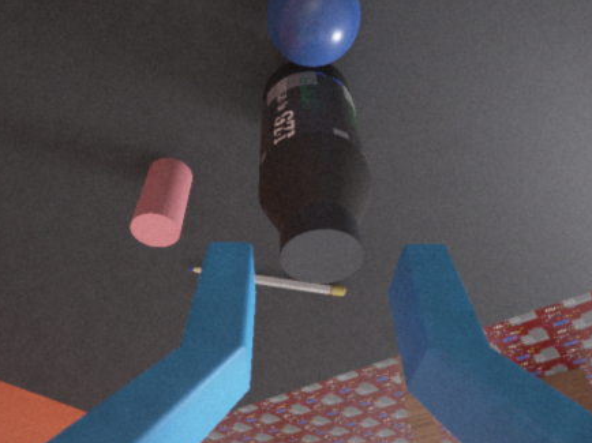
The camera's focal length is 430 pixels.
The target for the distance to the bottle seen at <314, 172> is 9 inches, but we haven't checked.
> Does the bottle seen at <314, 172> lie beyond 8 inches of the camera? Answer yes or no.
No
